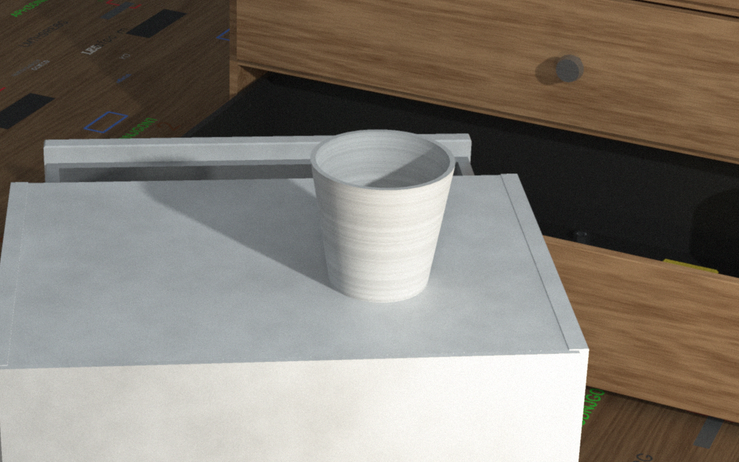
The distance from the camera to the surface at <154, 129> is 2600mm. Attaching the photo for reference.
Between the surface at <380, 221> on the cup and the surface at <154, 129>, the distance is 1456mm.
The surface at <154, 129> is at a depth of 2600mm.
